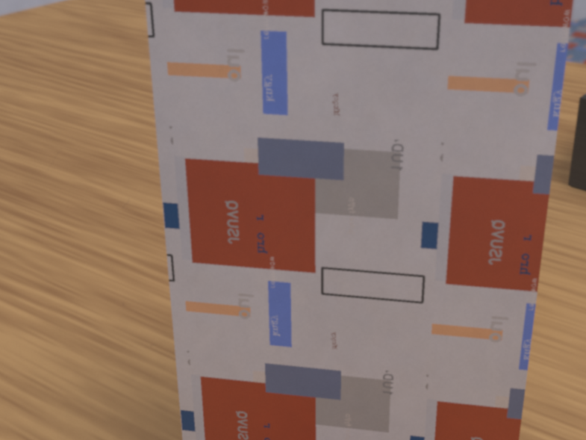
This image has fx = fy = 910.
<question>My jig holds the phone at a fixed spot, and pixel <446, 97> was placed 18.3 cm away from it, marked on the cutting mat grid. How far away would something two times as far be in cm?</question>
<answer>That comes to 36.6 cm.</answer>
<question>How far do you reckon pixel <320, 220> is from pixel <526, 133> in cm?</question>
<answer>From pixel <320, 220> to pixel <526, 133> it is 4.8 cm.</answer>
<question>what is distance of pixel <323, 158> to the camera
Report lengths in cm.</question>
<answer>The range from the camera to pixel <323, 158> is 19.4 cm.</answer>
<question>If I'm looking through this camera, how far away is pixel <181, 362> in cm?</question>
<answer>Relative to the camera, pixel <181, 362> sits at a depth of 22.6 cm.</answer>
